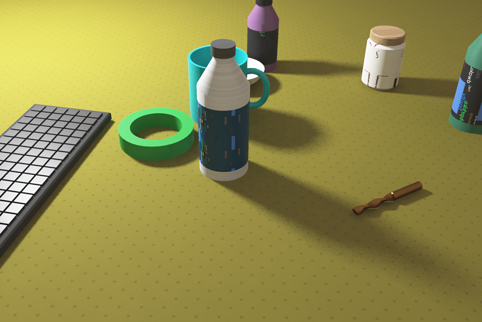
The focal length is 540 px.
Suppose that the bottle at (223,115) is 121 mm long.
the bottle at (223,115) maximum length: 121 mm
